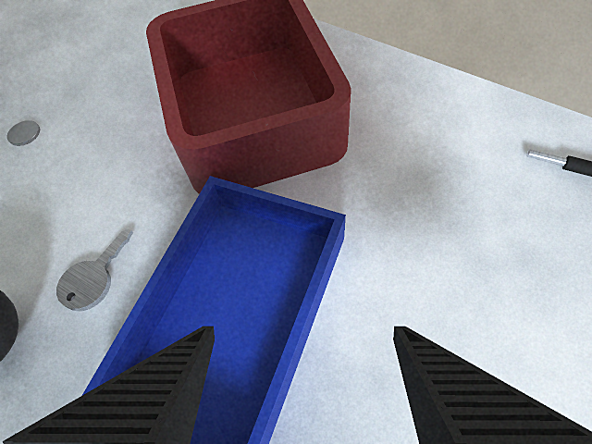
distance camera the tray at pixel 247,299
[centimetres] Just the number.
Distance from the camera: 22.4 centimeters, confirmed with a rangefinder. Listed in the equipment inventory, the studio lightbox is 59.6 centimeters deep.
22.4
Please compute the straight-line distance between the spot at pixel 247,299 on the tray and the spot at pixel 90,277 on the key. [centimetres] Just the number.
9.1
